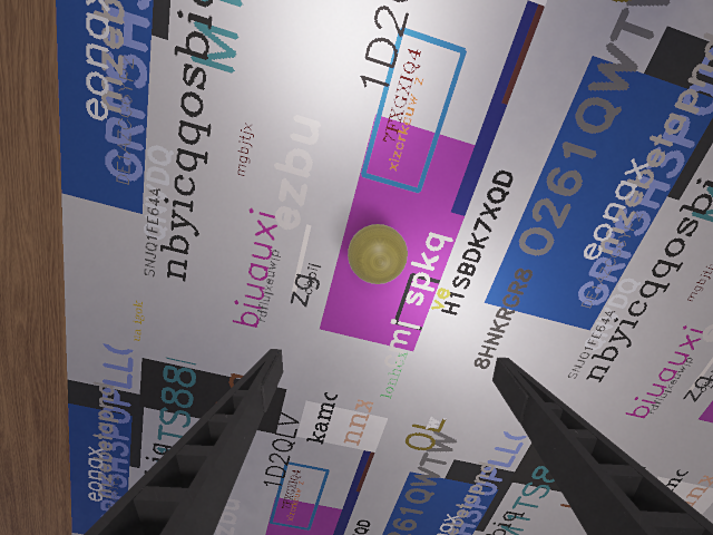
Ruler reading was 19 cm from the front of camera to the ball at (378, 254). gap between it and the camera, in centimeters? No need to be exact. 19 cm
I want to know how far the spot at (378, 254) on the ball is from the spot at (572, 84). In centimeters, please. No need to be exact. 20 cm
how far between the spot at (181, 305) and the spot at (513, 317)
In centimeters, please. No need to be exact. 31 cm
